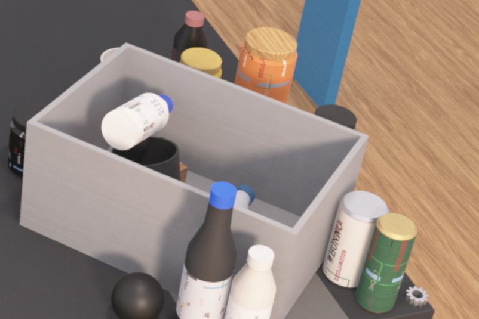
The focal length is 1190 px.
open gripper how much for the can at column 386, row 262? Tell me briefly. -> Maybe 0.05 m.
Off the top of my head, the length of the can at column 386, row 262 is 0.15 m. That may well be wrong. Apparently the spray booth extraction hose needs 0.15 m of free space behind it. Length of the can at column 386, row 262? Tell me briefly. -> 0.14 m, roughly.
